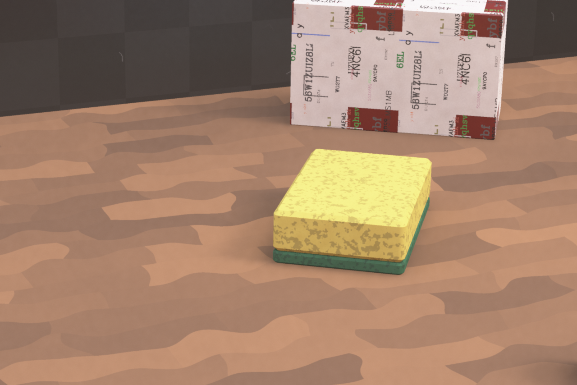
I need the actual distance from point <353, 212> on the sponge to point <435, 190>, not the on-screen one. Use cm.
Straight line: 11.7 centimetres.
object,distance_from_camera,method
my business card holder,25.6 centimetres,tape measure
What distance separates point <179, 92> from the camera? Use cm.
Roughly 112.2 centimetres from the viewpoint.
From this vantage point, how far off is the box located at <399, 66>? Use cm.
92.6 centimetres from the camera.
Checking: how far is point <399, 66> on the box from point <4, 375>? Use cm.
They're about 37 centimetres apart.
